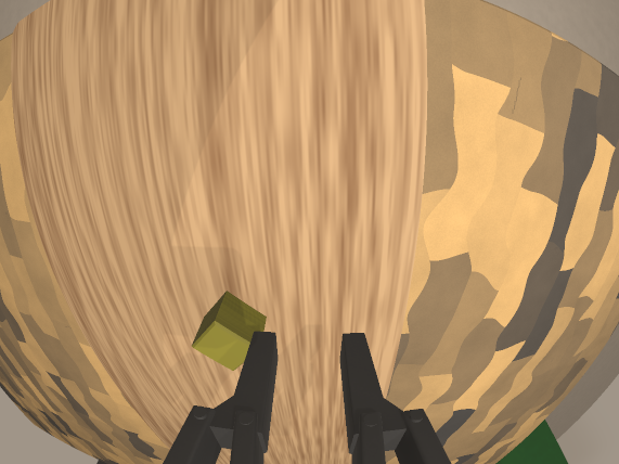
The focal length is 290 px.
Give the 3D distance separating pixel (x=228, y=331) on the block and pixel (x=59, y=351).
About 231 millimetres
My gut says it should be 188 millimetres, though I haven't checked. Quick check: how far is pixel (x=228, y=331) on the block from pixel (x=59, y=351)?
About 231 millimetres
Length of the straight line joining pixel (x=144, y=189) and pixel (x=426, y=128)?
About 138 millimetres
